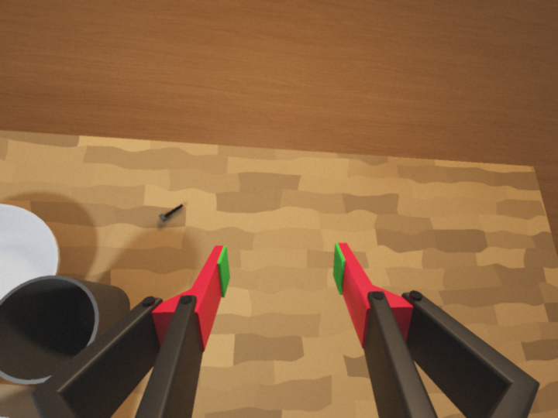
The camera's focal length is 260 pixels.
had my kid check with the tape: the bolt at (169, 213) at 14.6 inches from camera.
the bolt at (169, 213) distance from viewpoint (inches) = 14.6
